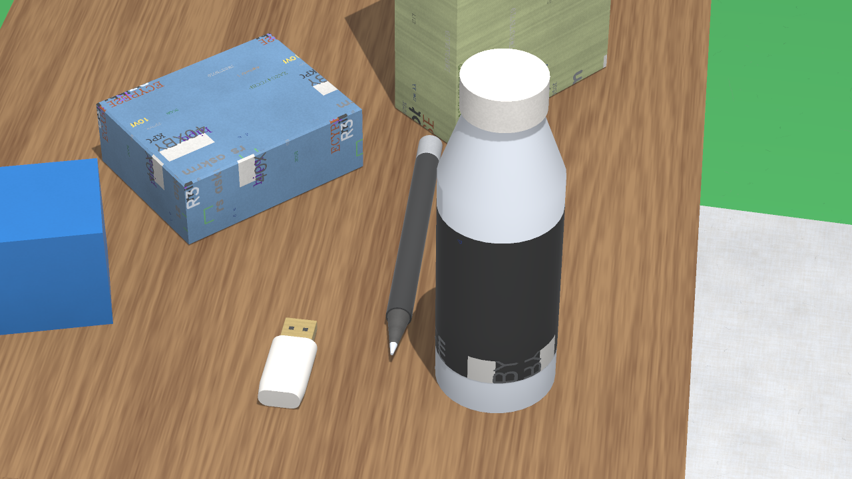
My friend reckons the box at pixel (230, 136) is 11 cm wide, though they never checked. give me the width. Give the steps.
Distance ≈ 91.3 cm
Edge pixels: (124, 182), (334, 87)
Apparent span = √((334 − 124)² + (182 − 87)²) = 230 px
Focal length ≈ 2250 px
Physical span = distance × apparent span ÷ focal length = 91.3 × 230 ÷ 2250 = 9.3 cm
